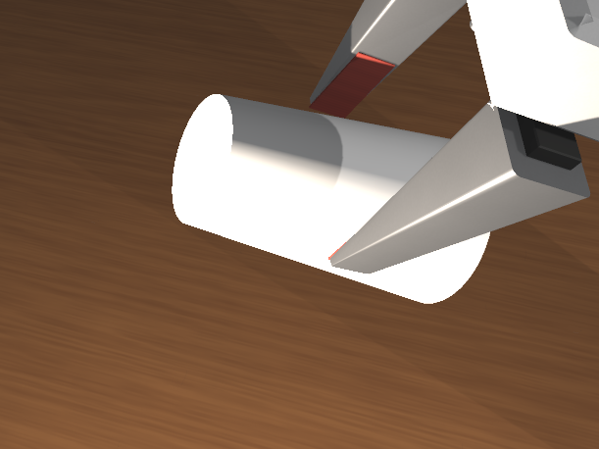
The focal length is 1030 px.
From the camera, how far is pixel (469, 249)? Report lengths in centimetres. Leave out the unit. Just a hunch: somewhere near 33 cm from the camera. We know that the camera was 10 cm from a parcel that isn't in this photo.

41.3

